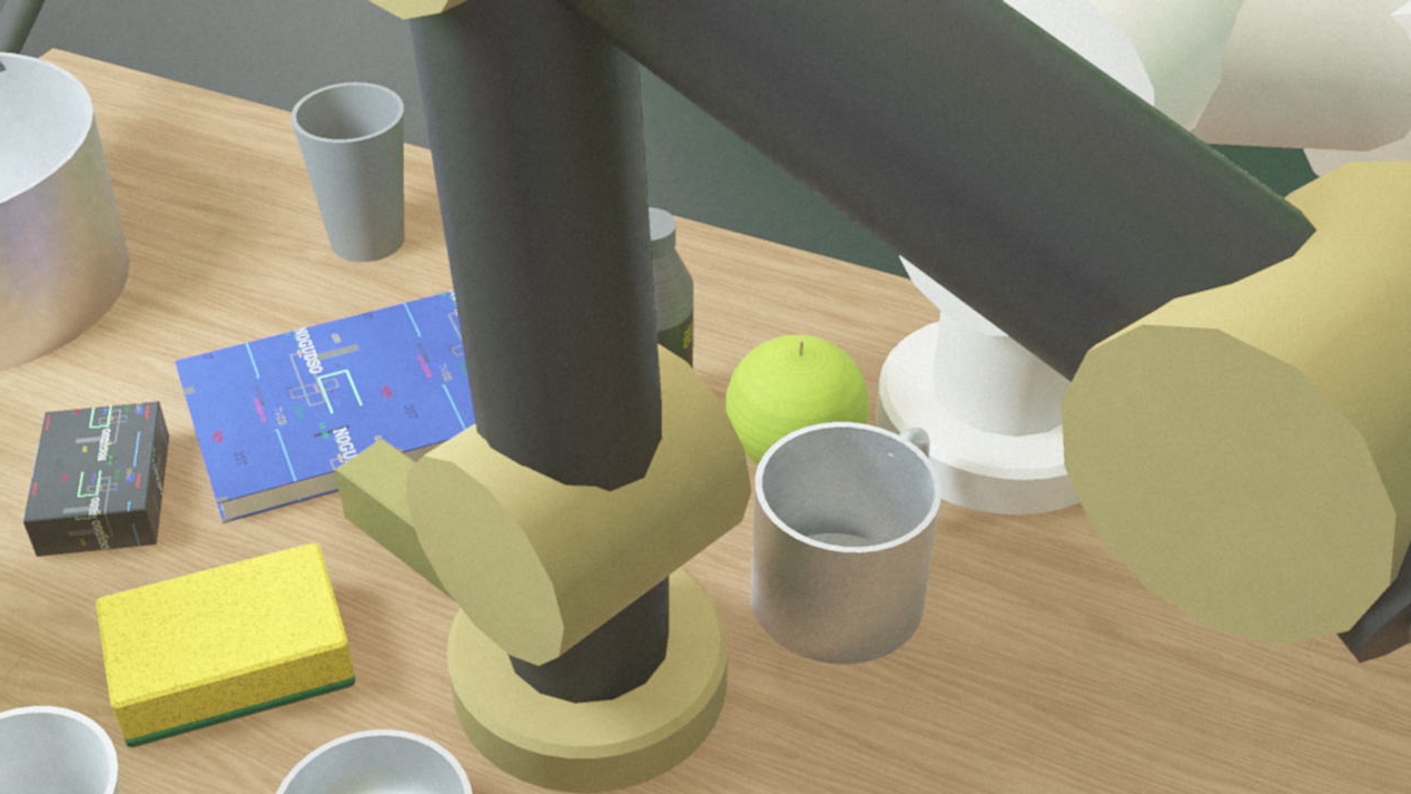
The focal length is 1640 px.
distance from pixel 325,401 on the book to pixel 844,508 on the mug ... 31 cm
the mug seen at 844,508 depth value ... 88 cm
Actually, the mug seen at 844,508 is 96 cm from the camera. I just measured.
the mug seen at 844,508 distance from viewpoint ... 96 cm
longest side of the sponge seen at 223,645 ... 12 cm
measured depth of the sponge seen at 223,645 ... 88 cm
